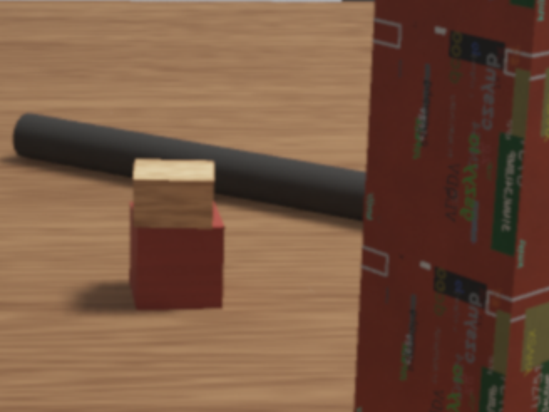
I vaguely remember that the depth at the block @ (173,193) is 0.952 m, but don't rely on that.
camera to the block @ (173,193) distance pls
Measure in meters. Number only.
0.772
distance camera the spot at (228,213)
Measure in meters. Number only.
0.924
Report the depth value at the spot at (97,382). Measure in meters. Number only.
0.708
